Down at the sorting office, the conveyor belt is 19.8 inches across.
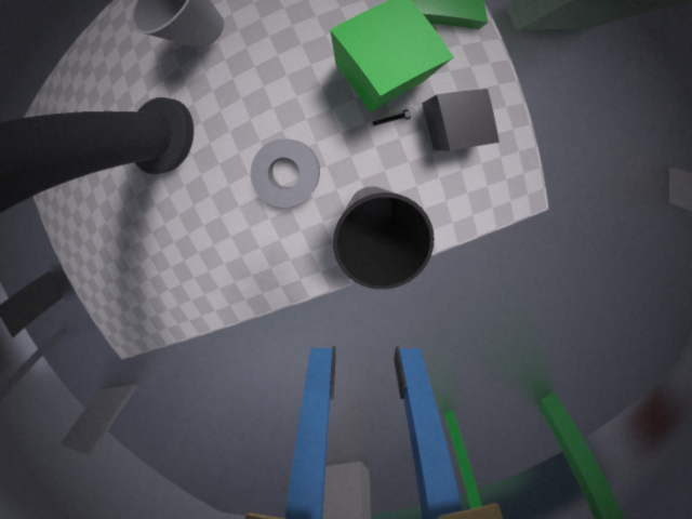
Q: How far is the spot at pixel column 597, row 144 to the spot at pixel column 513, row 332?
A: As the crow flies, the spot at pixel column 597, row 144 to the spot at pixel column 513, row 332 is 51.2 inches.
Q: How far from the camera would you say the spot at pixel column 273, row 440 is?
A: The spot at pixel column 273, row 440 is at a depth of 78.8 inches.
